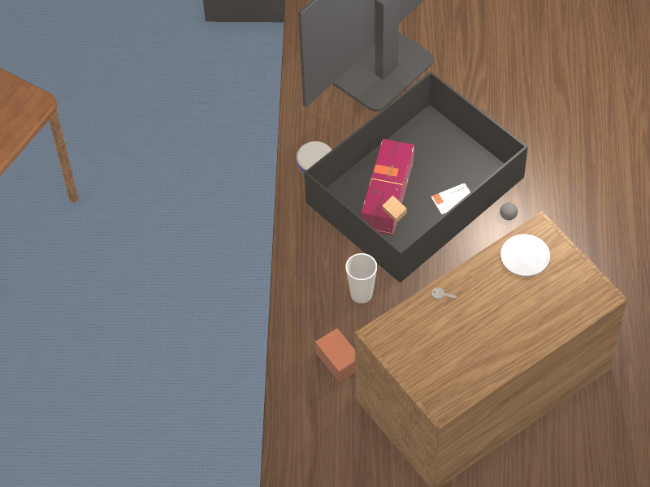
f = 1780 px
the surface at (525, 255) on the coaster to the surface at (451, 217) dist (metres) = 0.32
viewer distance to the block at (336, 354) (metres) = 3.75
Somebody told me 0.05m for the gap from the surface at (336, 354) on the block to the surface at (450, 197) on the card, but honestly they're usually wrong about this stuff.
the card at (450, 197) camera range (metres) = 4.02
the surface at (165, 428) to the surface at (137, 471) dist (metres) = 0.14
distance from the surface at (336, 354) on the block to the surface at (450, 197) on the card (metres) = 0.5
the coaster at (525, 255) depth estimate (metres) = 3.6
